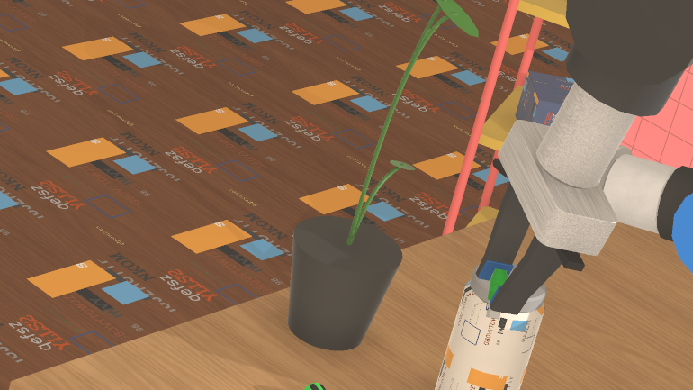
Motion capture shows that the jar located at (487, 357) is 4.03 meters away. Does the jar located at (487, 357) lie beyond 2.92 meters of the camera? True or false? true
